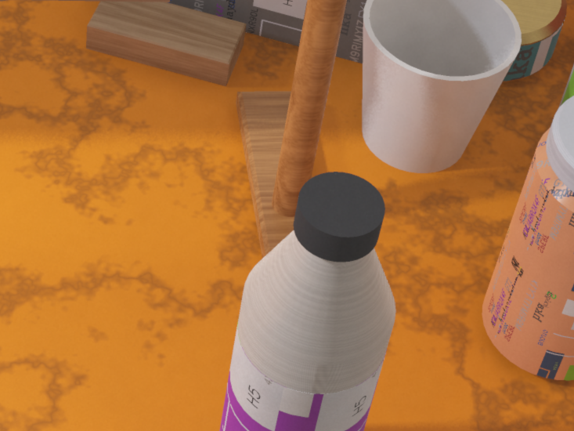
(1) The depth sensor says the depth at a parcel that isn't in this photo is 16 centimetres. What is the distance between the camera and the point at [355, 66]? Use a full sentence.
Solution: The distance between the lens and the point at [355, 66] is 84.4 centimetres.
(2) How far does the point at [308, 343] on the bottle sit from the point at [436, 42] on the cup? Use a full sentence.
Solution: As the crow flies, the point at [436, 42] on the cup to the point at [308, 343] on the bottle is 29.7 centimetres.
